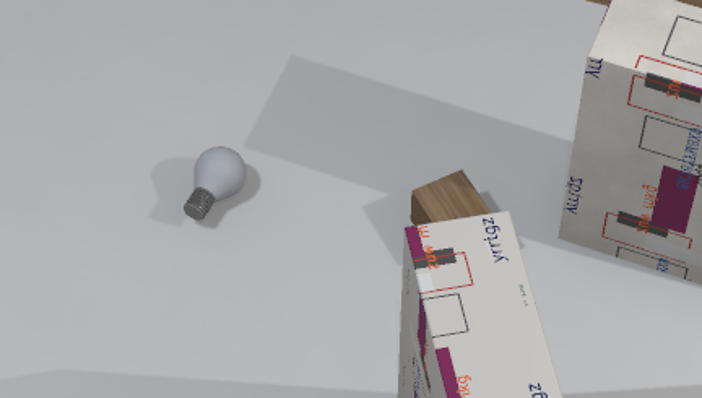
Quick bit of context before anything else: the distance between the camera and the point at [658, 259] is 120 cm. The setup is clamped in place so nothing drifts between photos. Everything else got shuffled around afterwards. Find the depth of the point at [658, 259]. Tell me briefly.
The depth is 120 cm.

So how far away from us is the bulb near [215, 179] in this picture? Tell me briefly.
The camera is 122 cm from the bulb near [215, 179].

